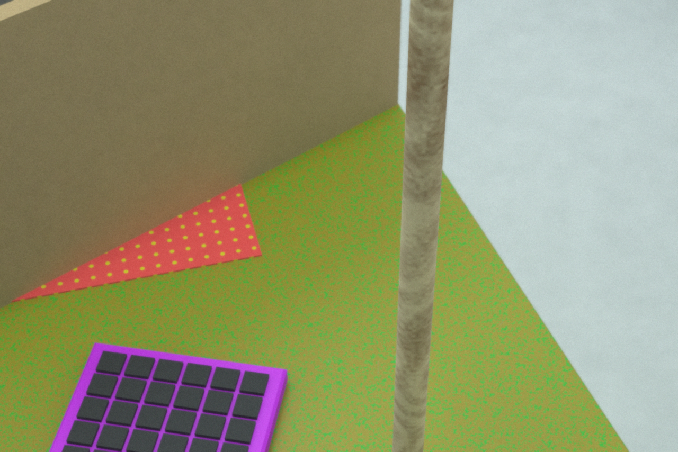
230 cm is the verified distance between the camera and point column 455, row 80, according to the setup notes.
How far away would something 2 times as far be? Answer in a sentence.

That comes to 460 cm.

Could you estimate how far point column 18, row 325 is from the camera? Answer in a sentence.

The camera depth at point column 18, row 325 is 86.4 cm.

